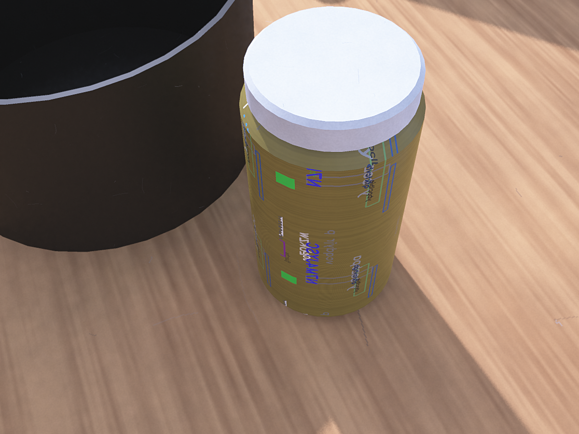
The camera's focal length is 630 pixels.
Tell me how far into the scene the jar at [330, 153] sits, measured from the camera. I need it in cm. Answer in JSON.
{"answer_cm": 22.3}
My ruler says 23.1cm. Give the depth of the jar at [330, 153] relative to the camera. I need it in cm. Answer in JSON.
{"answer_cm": 23.1}
